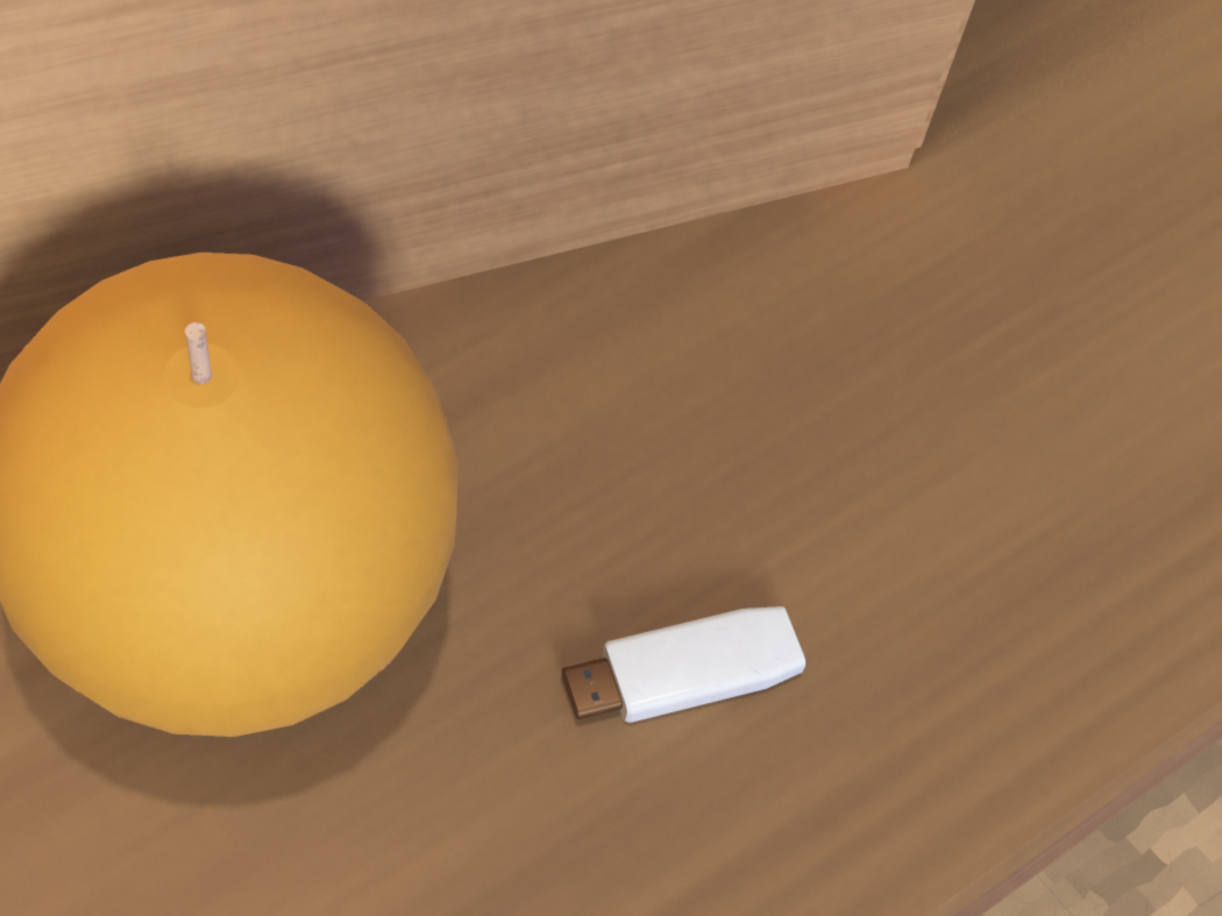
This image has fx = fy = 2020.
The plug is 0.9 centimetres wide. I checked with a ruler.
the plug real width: 0.9 centimetres
